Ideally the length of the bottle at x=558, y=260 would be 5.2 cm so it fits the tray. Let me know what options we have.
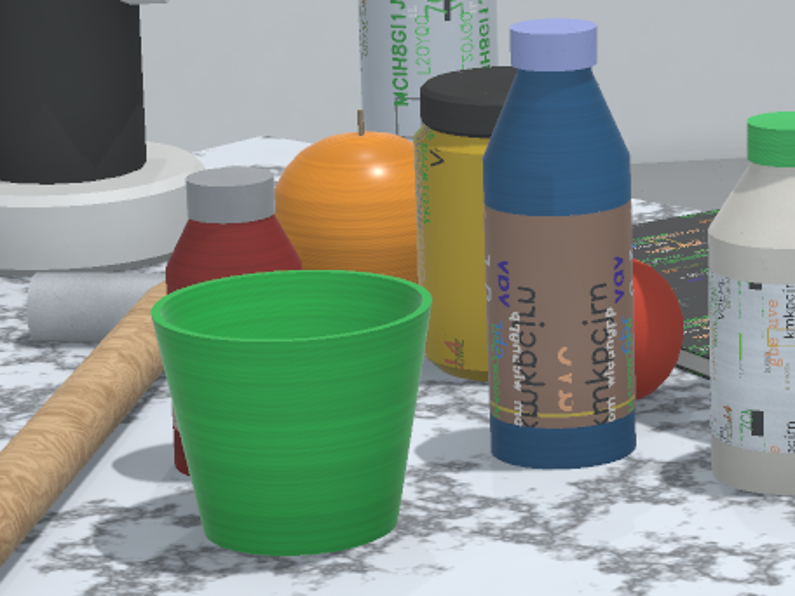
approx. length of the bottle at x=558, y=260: 15.6 cm
